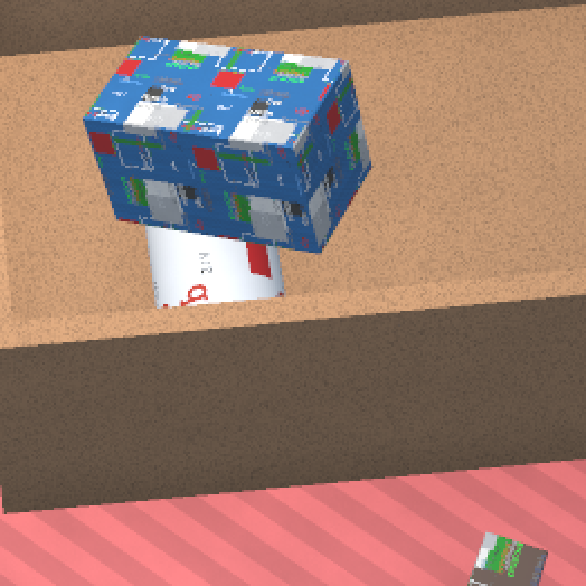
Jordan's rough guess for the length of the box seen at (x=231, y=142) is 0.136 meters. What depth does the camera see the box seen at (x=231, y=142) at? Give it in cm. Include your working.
Actual size ≈ 14.3 cm
Opposite edges: (86, 116), (370, 163)
Apparent size = √((370 − 86)² + (163 − 116)²) = 288 px
Focal length ≈ 2160 px
Distance = focal length × actual size / apparent size = 2160 × 14.3 / 288 = 107.2 cm
